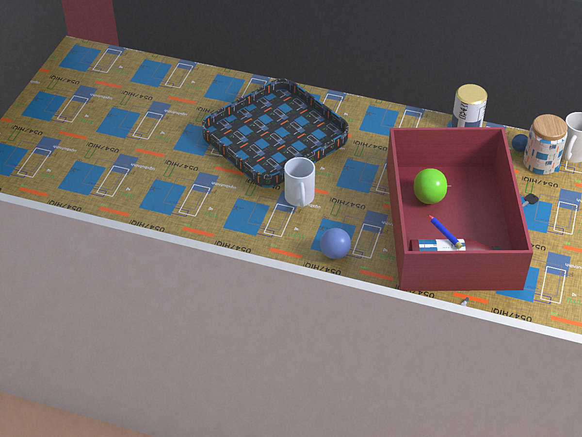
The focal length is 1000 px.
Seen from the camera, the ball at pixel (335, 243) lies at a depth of 2.12 m.
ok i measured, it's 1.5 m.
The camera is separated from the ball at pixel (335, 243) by 1.5 m.
